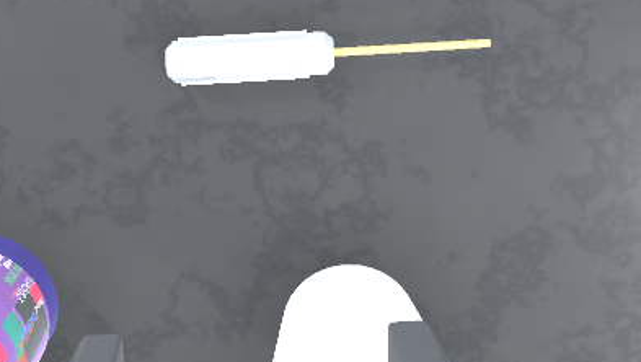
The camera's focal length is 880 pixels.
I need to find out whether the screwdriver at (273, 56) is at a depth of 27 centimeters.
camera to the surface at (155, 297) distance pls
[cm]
about 38 centimeters
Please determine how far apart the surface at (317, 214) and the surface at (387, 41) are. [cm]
about 8 centimeters
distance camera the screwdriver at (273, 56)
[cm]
about 33 centimeters
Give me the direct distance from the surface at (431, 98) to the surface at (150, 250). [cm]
about 13 centimeters
